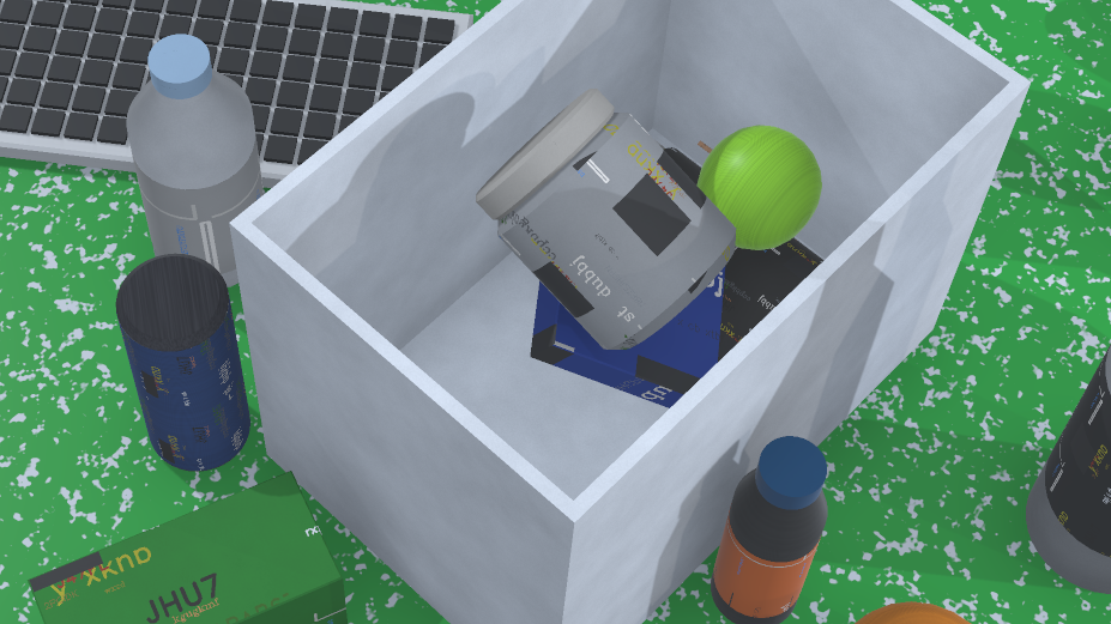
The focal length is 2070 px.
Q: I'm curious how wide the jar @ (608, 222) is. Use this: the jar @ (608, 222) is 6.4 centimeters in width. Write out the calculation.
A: Real size = 6.4 cm (from the question)
There's nothing to calculate: the width is 6.4 cm.
